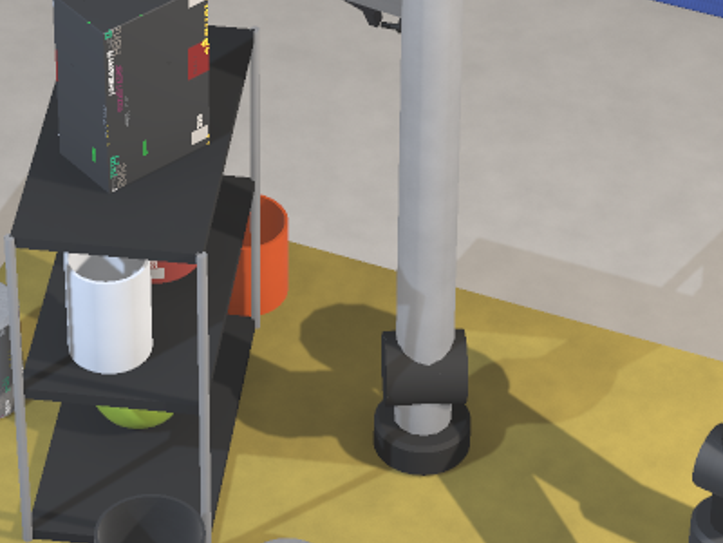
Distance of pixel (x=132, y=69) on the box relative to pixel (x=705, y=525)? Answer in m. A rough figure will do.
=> 0.6
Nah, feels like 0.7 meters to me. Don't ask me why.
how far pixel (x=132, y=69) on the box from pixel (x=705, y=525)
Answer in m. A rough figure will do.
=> 0.6
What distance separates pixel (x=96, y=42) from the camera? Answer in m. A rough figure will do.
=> 2.9
